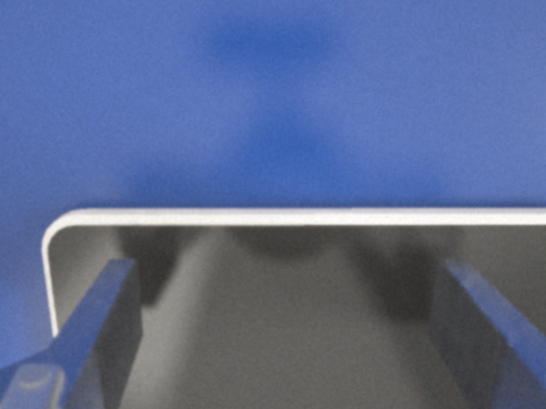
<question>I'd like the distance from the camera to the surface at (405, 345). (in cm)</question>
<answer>approximately 13.7 cm</answer>
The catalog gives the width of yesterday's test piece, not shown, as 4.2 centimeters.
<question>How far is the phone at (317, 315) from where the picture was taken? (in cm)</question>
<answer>approximately 13.4 cm</answer>
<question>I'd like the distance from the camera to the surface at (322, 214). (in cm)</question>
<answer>approximately 12.8 cm</answer>
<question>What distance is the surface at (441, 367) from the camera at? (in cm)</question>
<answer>approximately 13.9 cm</answer>
